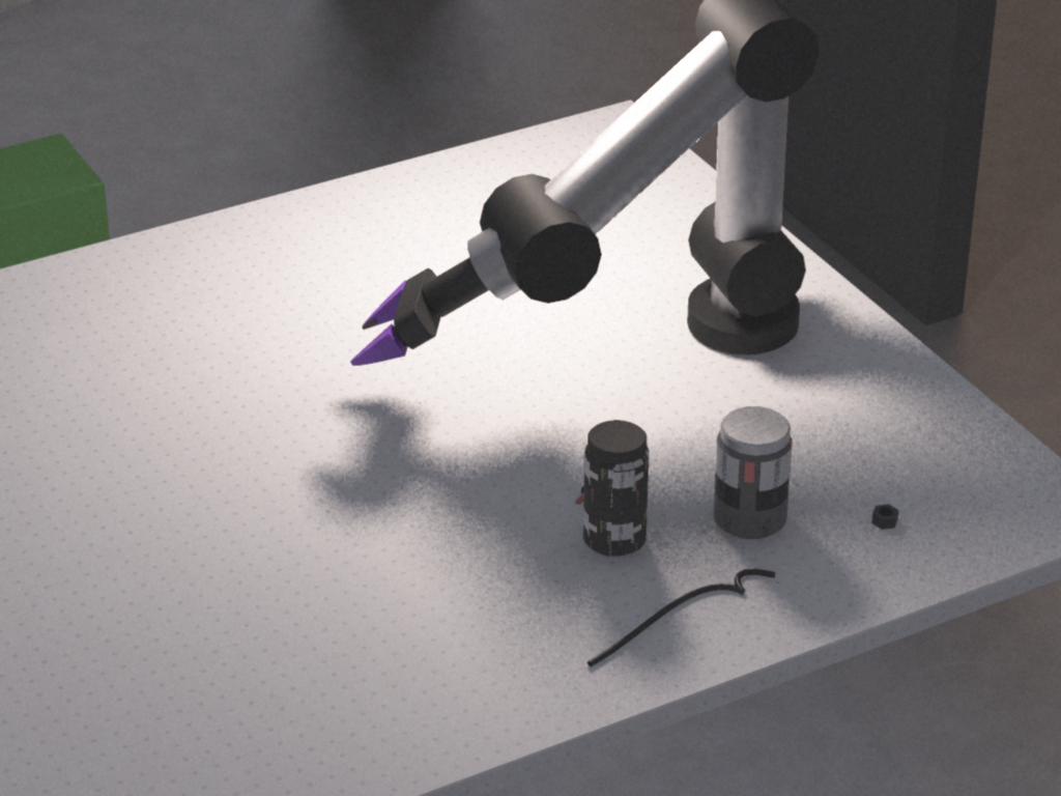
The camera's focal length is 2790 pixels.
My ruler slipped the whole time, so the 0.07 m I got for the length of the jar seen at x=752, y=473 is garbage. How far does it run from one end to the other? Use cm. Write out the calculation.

Depth ≈ 294.5 cm
Edge pixels: (747, 538), (757, 406)
Span in the image = √((757 − 747)² + (538 − 406)²) = 132 px
Real span = depth × span in the image / focal length = 294.5 × 132 / 2790 = 13.9 cm
